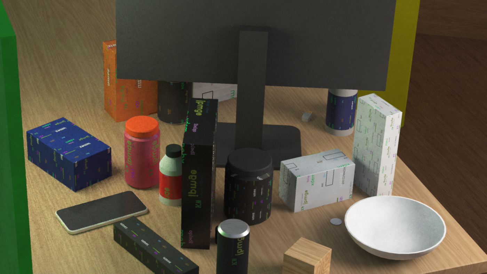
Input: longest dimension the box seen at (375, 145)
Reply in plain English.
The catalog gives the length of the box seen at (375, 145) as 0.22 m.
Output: The overall length of the box seen at (375, 145) works out to 0.22 m.
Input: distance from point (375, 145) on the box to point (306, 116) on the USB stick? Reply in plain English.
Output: Going straight from point (375, 145) on the box to point (306, 116) on the USB stick covers 0.37 m.
